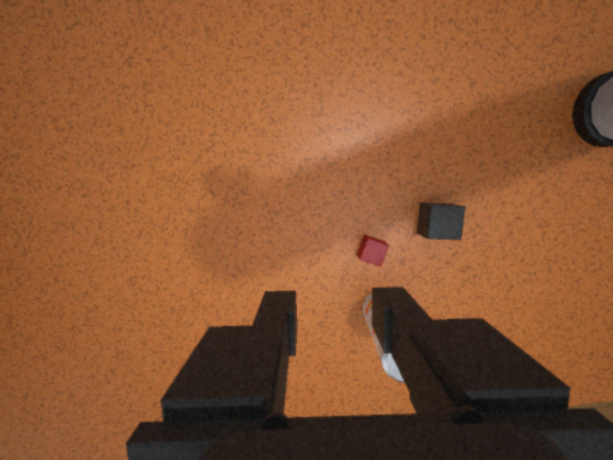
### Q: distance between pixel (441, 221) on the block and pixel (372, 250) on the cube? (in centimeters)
8.9 cm

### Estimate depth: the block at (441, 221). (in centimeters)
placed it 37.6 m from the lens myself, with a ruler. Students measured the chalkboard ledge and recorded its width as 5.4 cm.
I think there's been a mix-up: it looks like 37.6 cm, not 37.6 m.

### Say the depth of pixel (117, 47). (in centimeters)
39.2 cm

